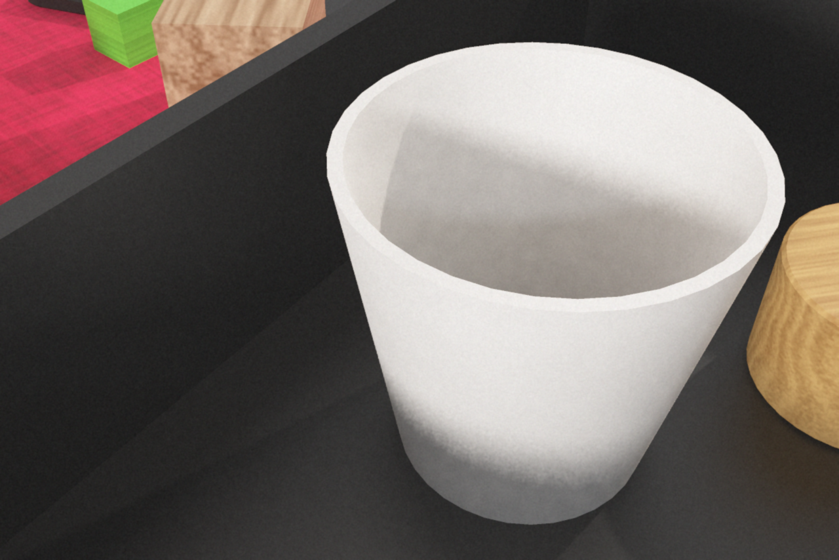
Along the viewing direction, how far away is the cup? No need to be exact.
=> 0.23 m.
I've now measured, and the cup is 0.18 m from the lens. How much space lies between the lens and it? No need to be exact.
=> 0.18 m.
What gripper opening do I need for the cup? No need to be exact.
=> 0.06 m.
